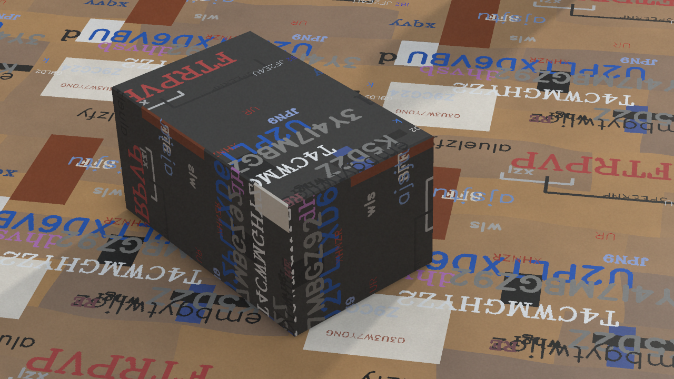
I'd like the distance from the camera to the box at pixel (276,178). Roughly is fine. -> 64 cm.
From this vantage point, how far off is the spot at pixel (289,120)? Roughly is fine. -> 68 cm.
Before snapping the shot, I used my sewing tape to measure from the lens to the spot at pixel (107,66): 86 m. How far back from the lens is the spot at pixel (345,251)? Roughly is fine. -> 66 cm.
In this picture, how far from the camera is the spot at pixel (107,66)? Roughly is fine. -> Roughly 86 cm. The 86 m figure must have the wrong number or unit.
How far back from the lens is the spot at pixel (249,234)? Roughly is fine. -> 66 cm.
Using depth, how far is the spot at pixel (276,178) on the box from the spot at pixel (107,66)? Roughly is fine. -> 25 cm.
